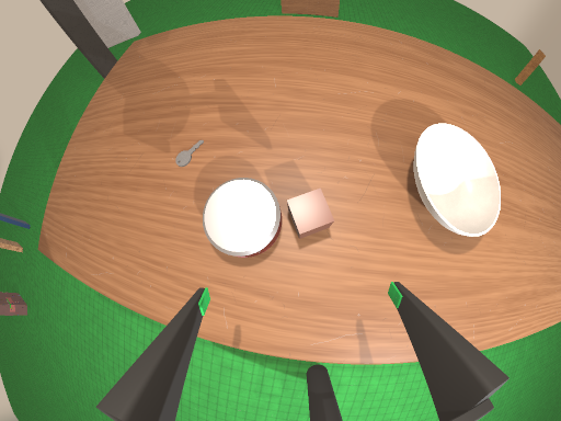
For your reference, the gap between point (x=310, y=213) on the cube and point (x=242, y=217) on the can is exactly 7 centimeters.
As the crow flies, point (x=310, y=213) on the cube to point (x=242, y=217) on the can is 7 centimeters.
